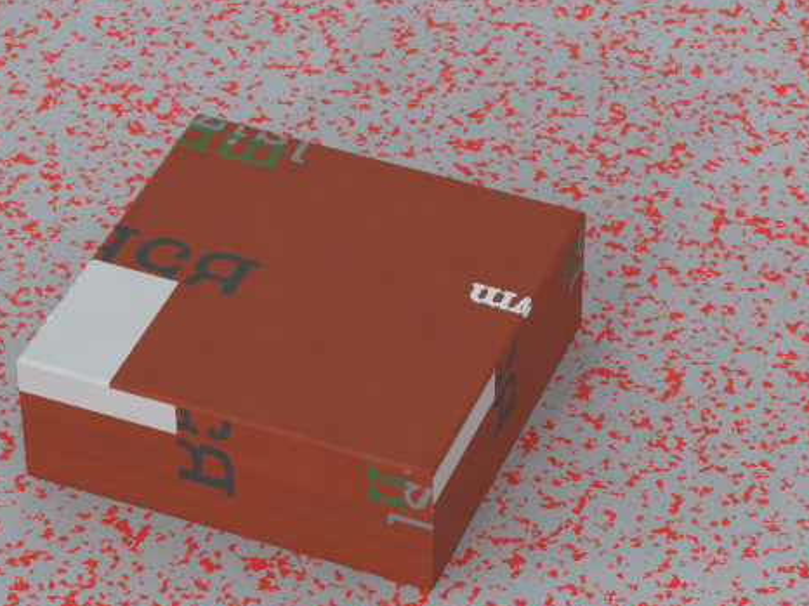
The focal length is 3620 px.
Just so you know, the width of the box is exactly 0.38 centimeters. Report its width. Roughly 8.5 centimeters. The 0.38 centimeters figure must have the wrong number or unit.
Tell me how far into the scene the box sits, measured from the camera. approximately 63.4 centimeters
